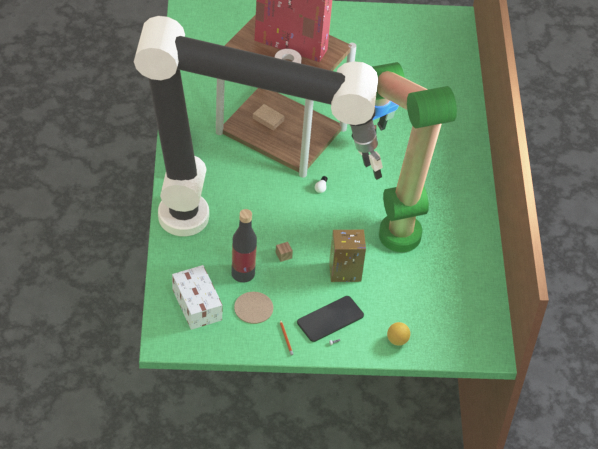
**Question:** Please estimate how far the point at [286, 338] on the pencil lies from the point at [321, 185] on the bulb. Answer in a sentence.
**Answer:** The 3D distance between the point at [286, 338] on the pencil and the point at [321, 185] on the bulb comes to 0.49 m.

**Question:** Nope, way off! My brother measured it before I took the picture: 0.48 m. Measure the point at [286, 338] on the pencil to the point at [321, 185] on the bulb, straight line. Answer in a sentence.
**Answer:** The Euclidean distance from the point at [286, 338] on the pencil to the point at [321, 185] on the bulb measures 0.48 m.

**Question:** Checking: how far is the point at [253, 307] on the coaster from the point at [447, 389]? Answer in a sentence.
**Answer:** Measured in 3D, the distance from the point at [253, 307] on the coaster to the point at [447, 389] is 1 m.

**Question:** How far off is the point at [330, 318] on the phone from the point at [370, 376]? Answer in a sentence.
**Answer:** Taking depth into account, the point at [330, 318] on the phone and the point at [370, 376] are 0.86 m apart.

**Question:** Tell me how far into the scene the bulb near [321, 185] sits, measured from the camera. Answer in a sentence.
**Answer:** The range from the camera to the bulb near [321, 185] is 3.81 m.

